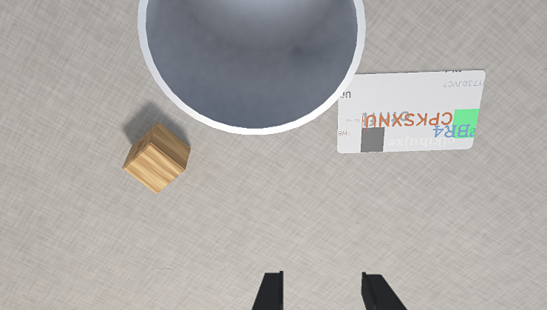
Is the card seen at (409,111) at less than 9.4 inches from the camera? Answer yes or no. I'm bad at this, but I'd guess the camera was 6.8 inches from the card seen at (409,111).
no
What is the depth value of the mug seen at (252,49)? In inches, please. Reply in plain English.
Depth: 11.7 inches.
